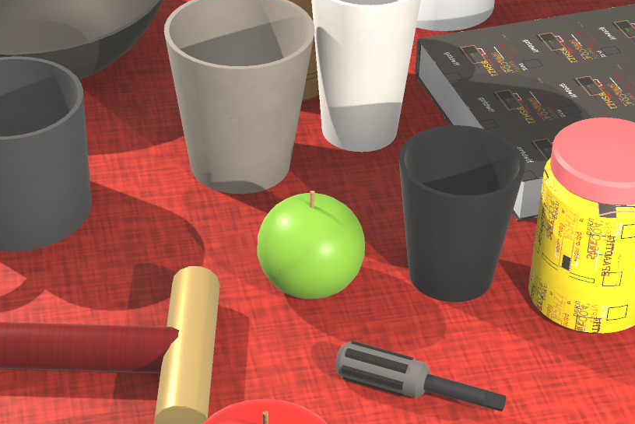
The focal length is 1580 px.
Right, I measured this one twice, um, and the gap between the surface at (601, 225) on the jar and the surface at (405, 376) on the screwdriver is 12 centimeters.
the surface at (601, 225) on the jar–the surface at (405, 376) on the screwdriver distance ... 12 centimeters
